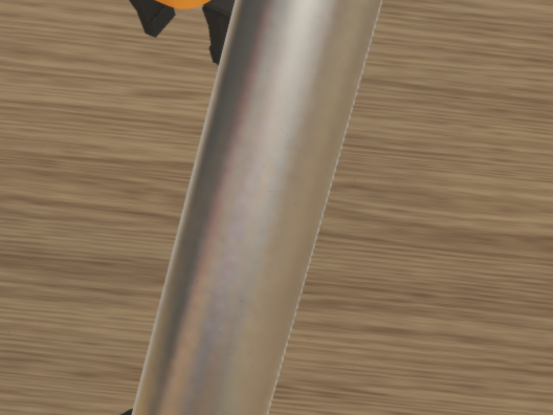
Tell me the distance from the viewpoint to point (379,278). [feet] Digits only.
12
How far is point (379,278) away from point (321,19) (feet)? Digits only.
7
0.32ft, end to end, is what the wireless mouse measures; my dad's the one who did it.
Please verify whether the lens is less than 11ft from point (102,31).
nope
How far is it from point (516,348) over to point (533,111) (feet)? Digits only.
2
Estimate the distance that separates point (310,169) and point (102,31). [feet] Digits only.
8
